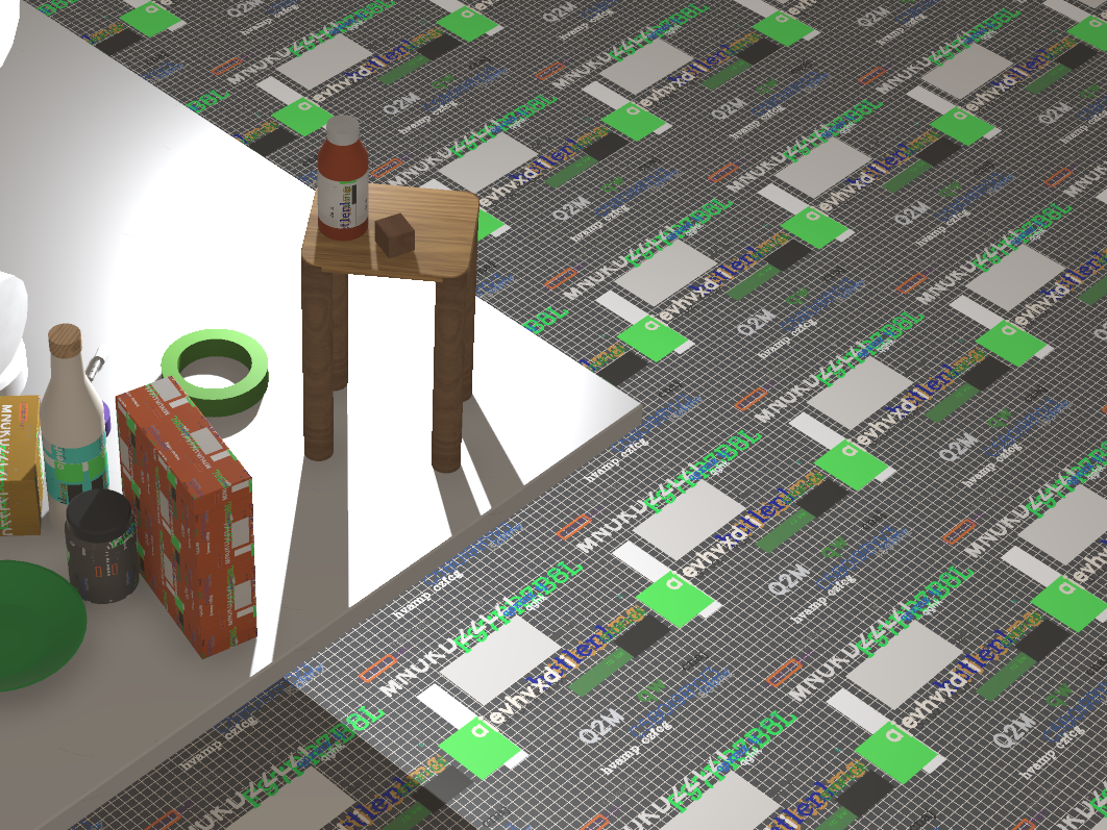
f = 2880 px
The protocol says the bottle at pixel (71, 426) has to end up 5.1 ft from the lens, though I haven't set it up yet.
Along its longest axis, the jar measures 0.4 ft.
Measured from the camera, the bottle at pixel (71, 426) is 8.8 ft away.
